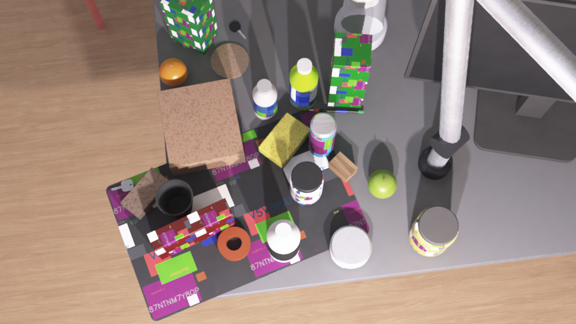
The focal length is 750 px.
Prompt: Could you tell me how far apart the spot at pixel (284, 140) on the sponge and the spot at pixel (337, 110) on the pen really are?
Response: about 0.5ft

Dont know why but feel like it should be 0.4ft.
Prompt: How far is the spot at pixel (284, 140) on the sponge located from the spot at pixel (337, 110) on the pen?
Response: about 0.5ft

